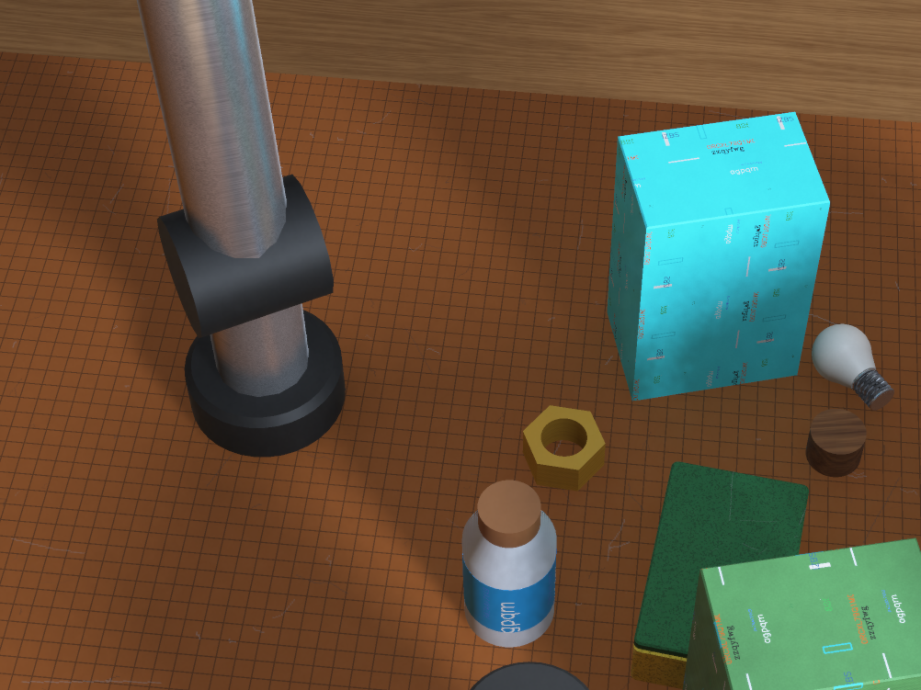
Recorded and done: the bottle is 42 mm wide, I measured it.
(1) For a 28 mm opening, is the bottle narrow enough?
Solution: no
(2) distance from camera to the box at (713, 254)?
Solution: 944 mm
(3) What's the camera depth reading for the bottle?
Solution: 888 mm
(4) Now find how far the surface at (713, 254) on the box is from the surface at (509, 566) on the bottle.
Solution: 181 mm
